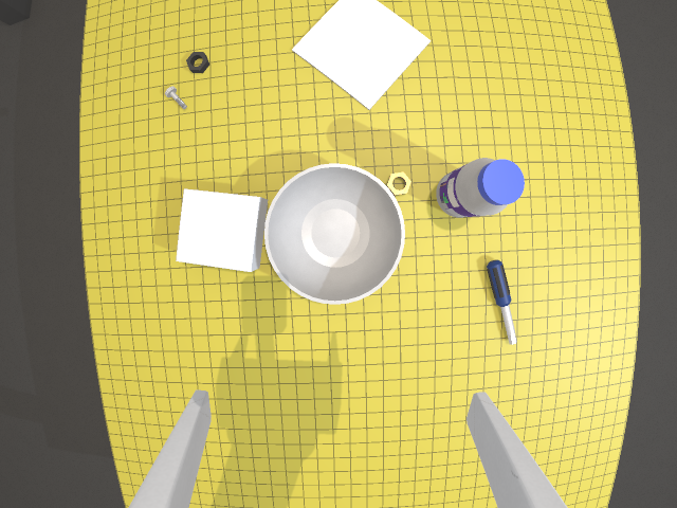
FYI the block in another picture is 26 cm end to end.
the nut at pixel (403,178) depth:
39.1 cm
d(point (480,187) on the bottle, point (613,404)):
32.4 cm
